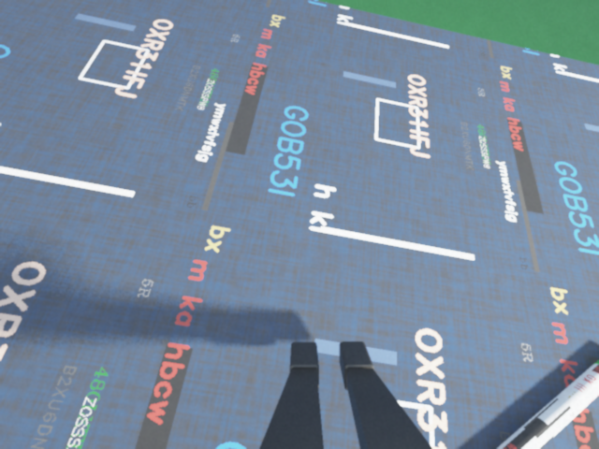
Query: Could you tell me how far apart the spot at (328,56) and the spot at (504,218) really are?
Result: Roughly 5.9 inches in a straight line.
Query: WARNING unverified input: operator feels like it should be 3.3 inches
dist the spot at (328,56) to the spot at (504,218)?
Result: ~5.9 inches
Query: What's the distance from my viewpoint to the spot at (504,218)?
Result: About 7.3 inches from the camera.
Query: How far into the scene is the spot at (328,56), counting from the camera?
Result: Estimated at 8.9 inches.
